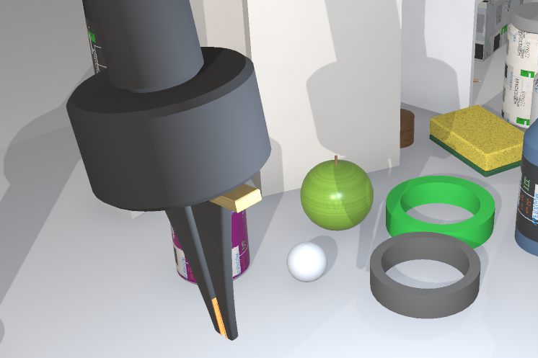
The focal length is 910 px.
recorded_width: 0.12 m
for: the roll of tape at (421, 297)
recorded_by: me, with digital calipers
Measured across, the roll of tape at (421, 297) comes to 0.12 m.
